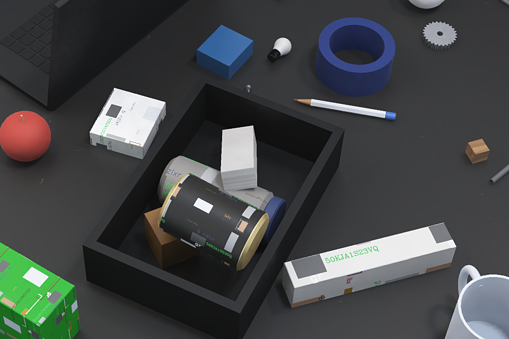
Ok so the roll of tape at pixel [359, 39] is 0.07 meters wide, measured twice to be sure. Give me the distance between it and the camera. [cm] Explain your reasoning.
Physical size: about 7.0 cm (as stated)
Endpoints: (317, 49), (392, 64)
Size in pixels = sqrt((392 - 317)^2 + (64 - 49)^2) = 76 px
Focal length: about 1170 px
Depth = focal length * physical size / size in pixels = 1170 * 7.0 / 76 = 107.8 cm
